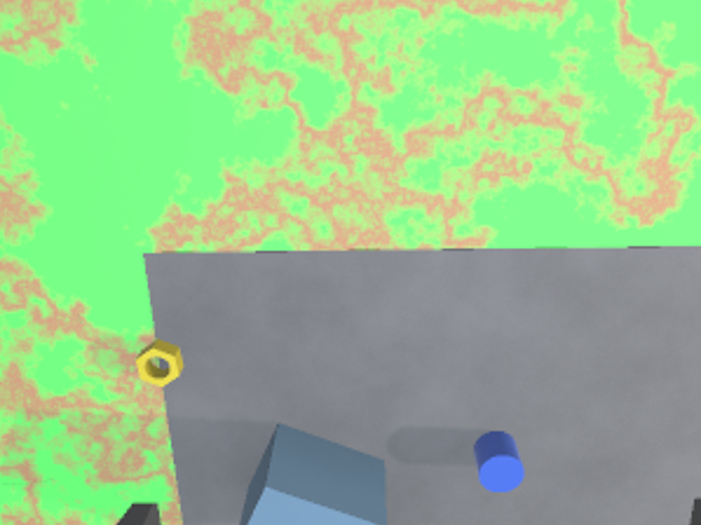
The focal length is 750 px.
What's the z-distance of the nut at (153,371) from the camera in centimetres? 38 cm
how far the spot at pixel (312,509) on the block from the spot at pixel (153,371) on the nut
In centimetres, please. 10.6 cm
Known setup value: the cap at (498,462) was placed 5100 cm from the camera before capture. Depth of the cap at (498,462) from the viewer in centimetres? I think there's been a mix-up: it looks like 37.6 cm, not 5100 cm.
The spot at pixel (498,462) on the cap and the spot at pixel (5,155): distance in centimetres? 27.6 cm
